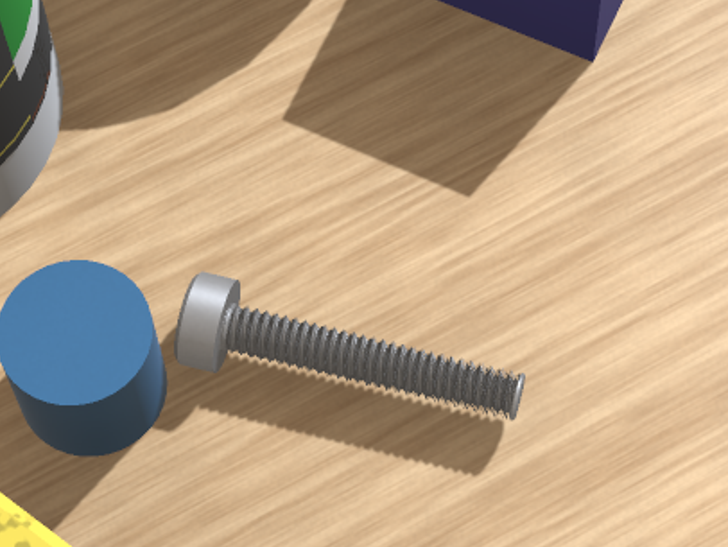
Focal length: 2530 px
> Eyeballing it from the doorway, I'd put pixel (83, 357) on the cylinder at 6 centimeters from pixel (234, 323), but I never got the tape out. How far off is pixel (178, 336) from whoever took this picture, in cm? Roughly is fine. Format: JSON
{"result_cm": 40}
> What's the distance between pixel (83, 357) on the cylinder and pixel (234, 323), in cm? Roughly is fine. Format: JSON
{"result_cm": 3}
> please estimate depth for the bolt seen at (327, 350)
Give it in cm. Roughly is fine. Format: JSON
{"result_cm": 40}
